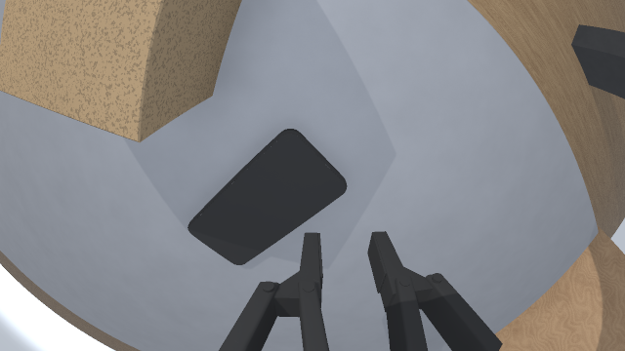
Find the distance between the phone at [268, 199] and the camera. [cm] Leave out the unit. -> 21.2
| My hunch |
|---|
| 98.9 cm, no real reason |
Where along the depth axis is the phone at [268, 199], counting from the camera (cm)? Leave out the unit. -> 21.2
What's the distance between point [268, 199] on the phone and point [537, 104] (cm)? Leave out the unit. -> 29.2
